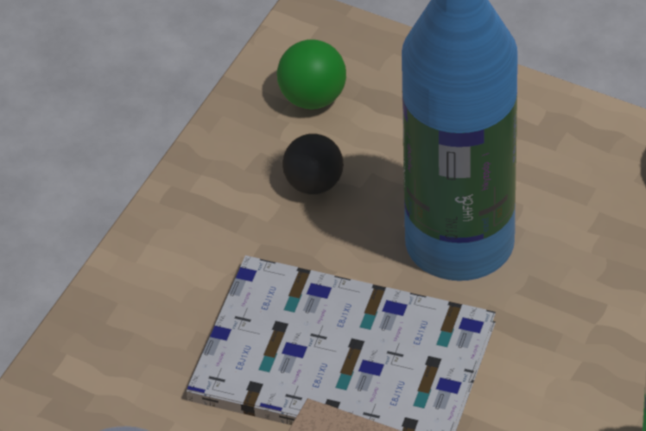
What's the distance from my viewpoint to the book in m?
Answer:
2.3 metres
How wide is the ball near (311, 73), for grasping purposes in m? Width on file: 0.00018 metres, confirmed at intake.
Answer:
About 0.05 metres, going by the photo. Is 0.00018 metres a typo?
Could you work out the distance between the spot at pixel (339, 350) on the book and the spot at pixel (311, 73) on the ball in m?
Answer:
0.23 metres
